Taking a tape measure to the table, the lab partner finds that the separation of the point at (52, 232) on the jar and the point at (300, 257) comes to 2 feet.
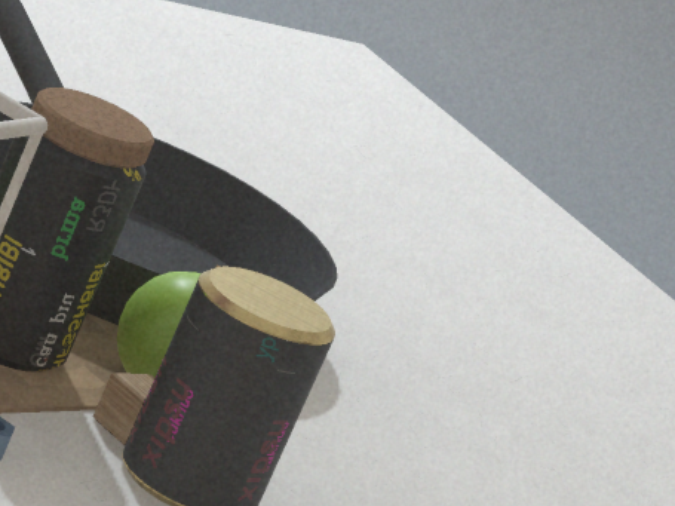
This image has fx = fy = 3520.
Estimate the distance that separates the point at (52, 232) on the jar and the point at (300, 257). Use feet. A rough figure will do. 2 feet.
